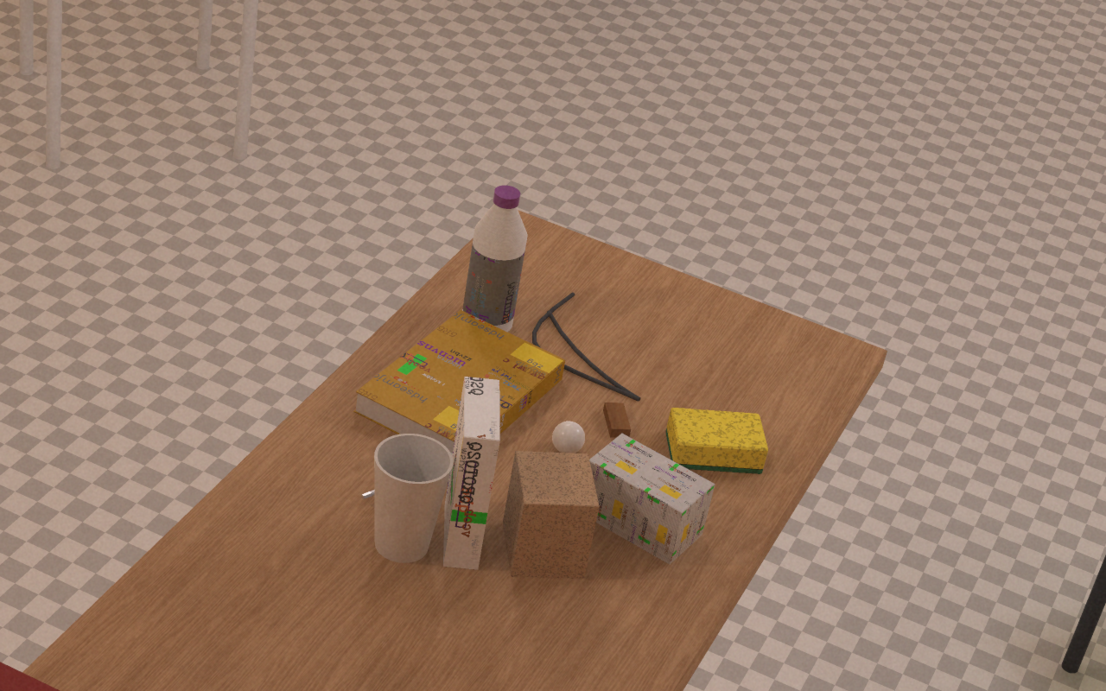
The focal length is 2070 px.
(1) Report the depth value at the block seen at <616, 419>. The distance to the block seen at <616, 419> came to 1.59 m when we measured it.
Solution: 1.59 m.
